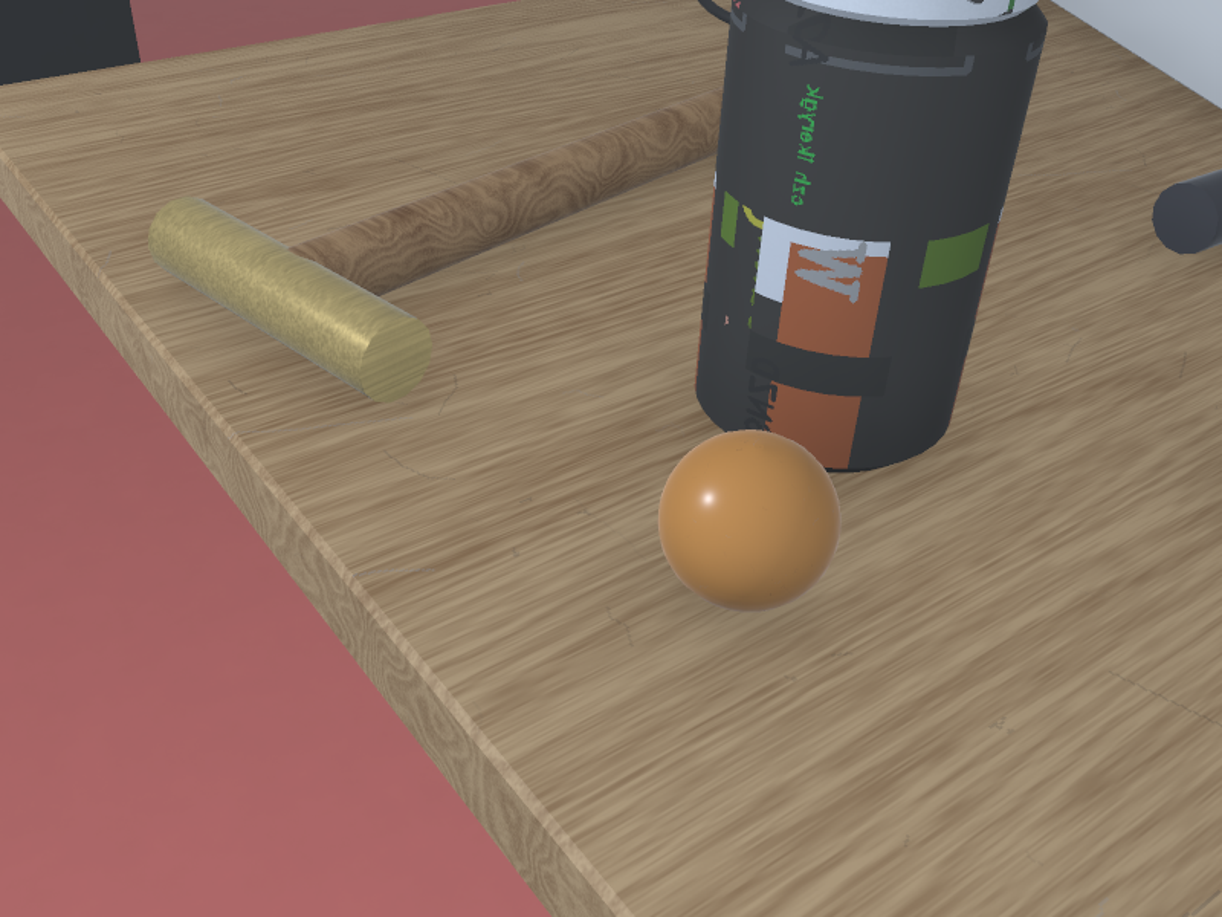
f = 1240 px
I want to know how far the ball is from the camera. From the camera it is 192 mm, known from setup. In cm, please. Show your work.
Distance from the camera = 19.2 cm (given)
So the depth is 19.2 cm.
